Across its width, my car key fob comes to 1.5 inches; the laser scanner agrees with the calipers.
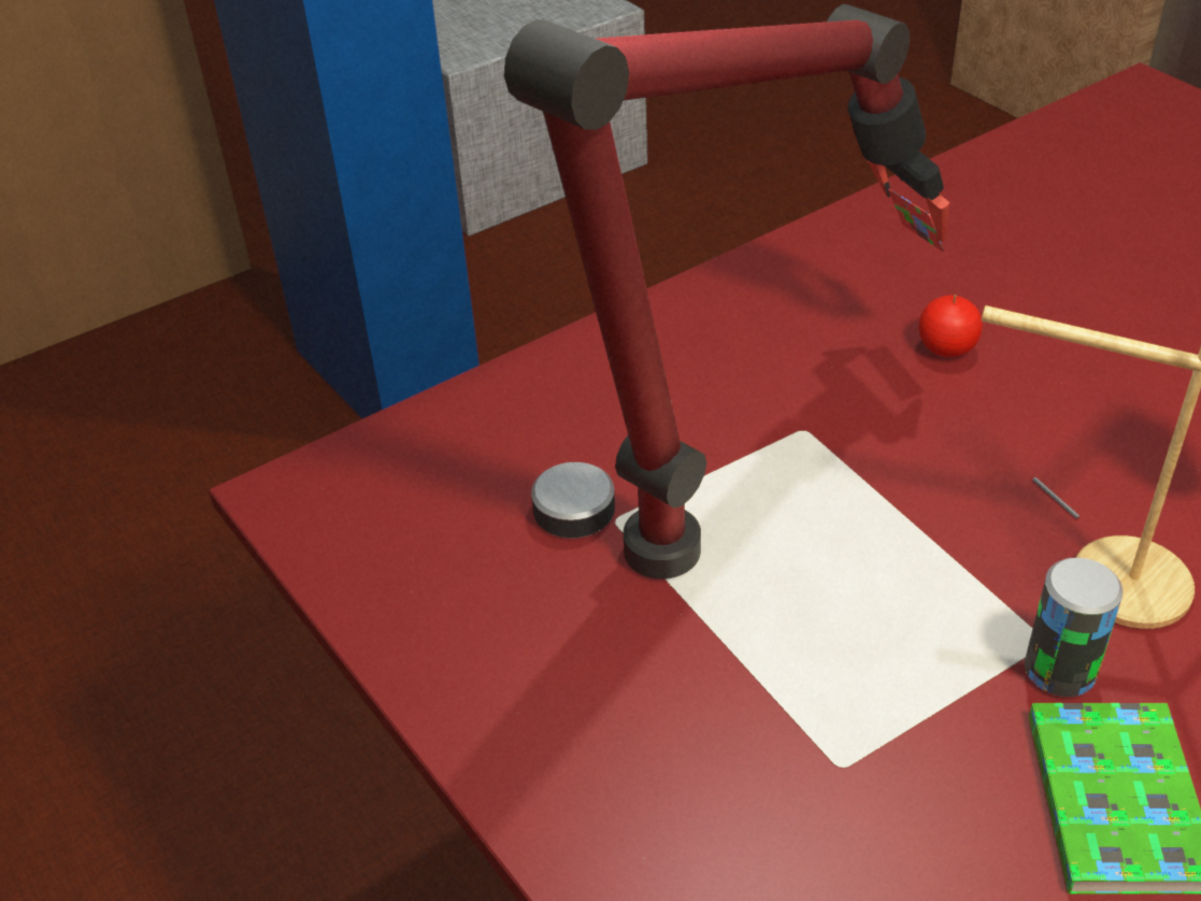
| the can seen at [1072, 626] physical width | 2.5 inches |
